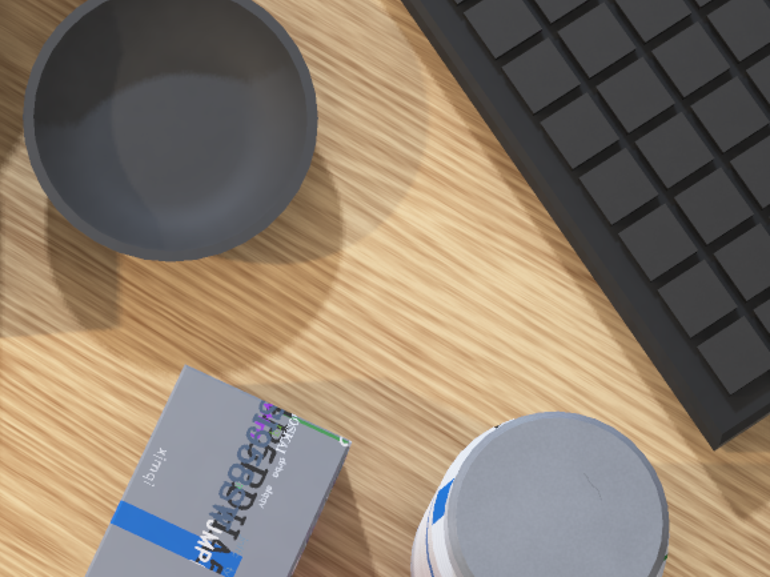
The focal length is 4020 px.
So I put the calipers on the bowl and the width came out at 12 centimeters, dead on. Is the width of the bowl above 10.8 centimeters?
yes

